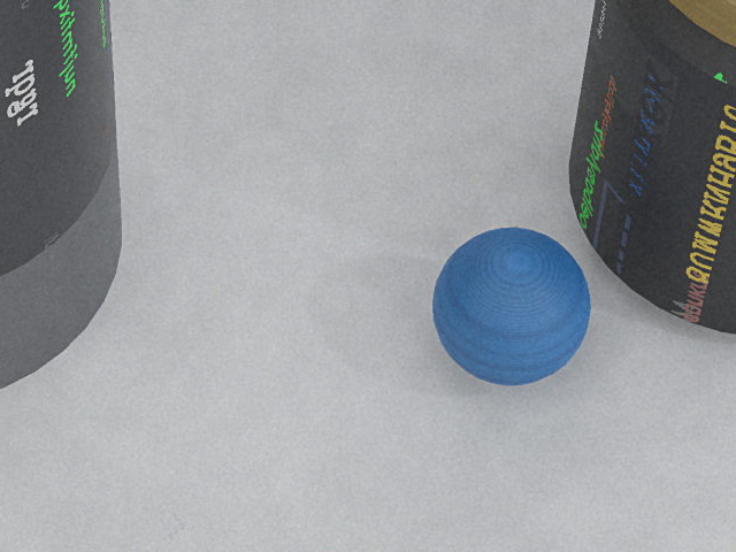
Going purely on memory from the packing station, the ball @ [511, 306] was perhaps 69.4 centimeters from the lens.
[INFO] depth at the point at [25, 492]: 57.8 centimeters
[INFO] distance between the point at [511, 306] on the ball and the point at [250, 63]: 10.6 centimeters
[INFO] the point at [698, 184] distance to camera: 56.4 centimeters
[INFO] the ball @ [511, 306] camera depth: 57.2 centimeters
